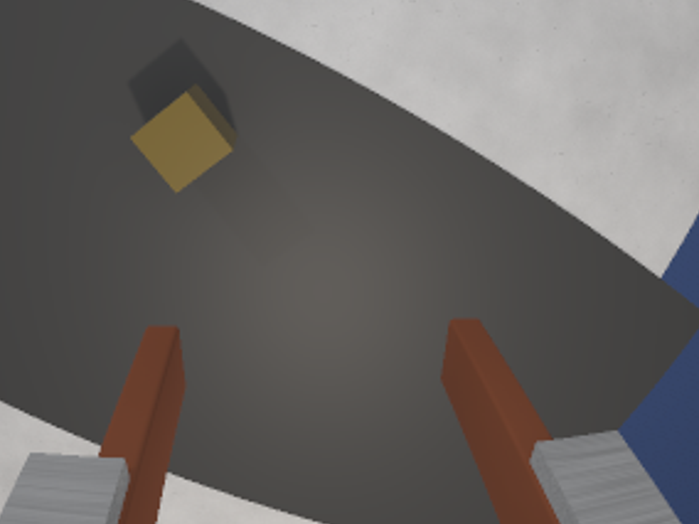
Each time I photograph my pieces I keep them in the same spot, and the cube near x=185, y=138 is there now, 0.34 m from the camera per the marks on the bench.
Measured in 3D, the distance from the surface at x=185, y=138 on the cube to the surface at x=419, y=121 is 0.17 m.
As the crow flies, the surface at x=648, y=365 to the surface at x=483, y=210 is 0.28 m.
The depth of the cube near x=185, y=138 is 0.34 m.
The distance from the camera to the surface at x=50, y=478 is 0.12 m.
